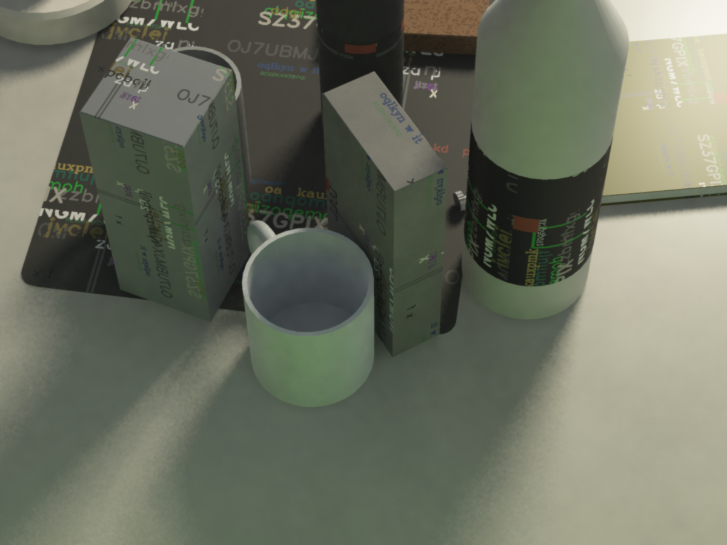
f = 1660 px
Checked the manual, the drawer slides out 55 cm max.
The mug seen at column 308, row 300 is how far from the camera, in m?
1.133

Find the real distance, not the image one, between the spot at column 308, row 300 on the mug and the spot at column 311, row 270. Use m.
0.035

